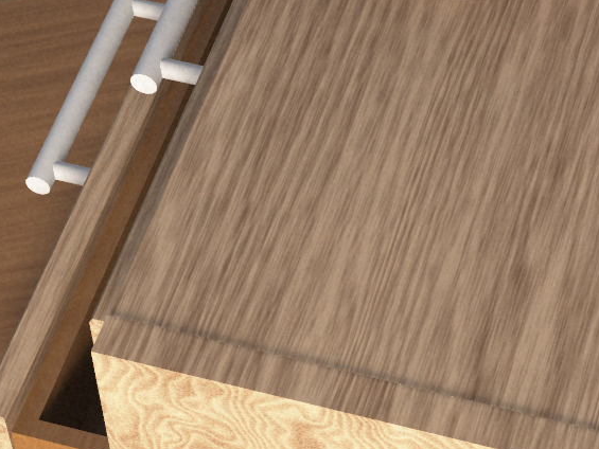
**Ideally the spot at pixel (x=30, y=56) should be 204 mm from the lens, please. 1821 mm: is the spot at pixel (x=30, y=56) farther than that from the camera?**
No

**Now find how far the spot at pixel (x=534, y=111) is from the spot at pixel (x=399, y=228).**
70 mm

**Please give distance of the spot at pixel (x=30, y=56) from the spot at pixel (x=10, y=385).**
565 mm

